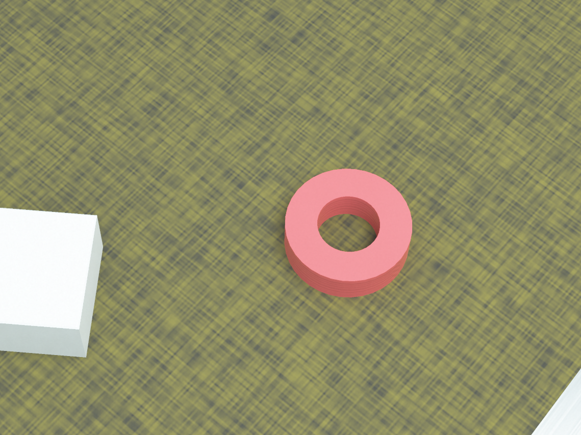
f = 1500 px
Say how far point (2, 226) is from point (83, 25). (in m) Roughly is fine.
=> 0.15 metres
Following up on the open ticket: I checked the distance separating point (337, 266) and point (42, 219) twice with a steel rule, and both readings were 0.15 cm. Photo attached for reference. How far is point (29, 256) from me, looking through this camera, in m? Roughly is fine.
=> 0.73 metres
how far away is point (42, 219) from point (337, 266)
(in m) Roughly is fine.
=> Roughly 0.15 metres. The 0.15 cm figure must have the wrong number or unit.
